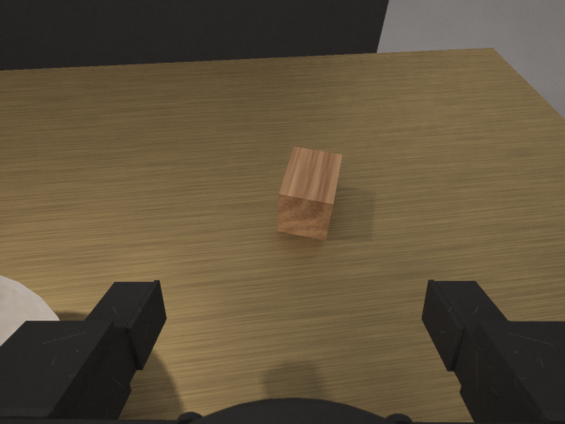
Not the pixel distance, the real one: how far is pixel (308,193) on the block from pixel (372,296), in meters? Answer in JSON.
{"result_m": 0.066}
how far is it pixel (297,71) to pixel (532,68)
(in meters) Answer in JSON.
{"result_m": 2.376}
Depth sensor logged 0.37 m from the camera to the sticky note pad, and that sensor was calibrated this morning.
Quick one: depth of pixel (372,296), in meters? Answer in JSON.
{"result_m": 0.19}
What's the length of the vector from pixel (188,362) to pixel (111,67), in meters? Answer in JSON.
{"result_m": 0.284}
